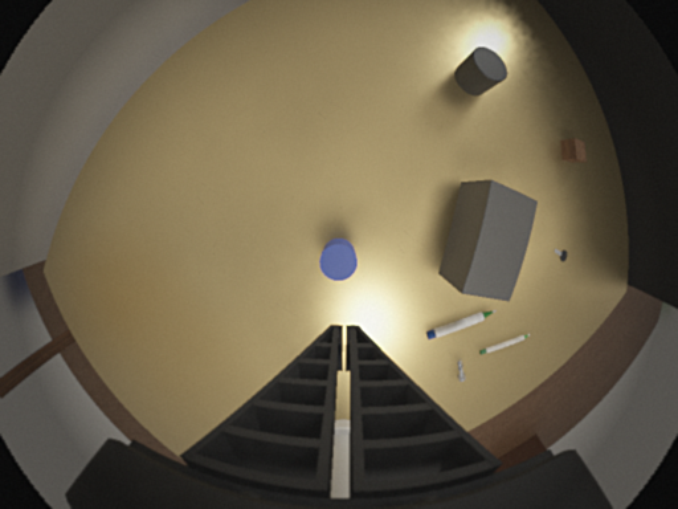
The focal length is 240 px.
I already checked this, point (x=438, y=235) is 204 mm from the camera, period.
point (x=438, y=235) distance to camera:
204 mm
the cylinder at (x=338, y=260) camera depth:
183 mm
